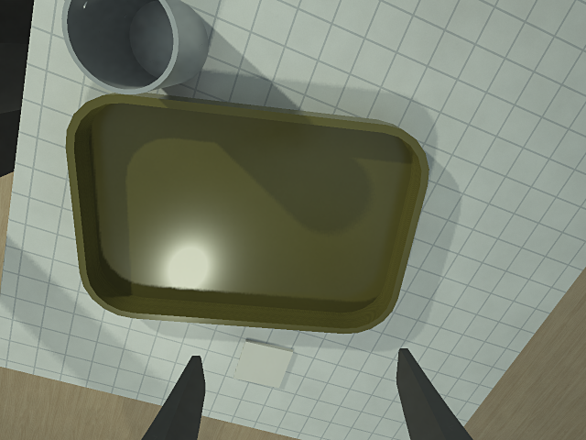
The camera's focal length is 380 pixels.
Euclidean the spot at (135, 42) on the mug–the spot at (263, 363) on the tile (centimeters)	36.1
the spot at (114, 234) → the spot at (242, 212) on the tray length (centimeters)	13.2
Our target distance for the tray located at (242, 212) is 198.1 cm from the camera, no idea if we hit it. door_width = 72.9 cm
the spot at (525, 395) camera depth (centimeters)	147.7
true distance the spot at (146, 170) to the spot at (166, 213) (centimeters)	4.5
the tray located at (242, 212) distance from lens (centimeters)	38.6
